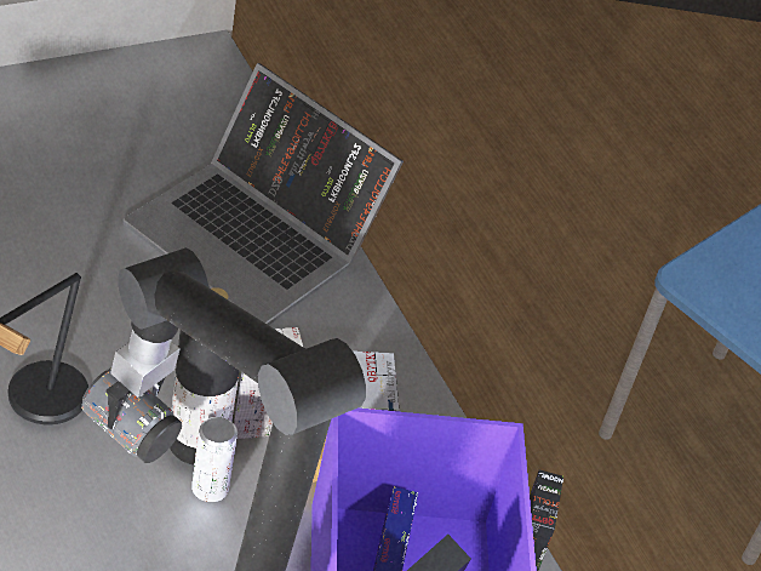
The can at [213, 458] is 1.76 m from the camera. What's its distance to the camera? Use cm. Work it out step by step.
Depth ≈ 176.0 cm (your figure)
Answer: 176.0 cm
